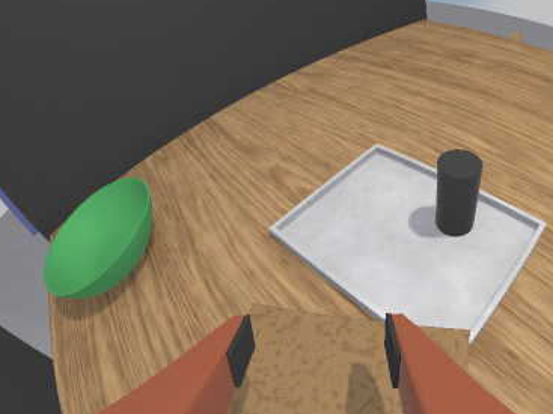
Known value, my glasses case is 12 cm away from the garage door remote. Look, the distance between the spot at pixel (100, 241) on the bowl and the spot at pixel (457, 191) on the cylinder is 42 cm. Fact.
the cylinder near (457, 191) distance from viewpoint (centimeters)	21
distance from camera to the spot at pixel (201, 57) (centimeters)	51
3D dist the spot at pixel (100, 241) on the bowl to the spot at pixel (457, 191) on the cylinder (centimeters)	42
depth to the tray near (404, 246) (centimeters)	26
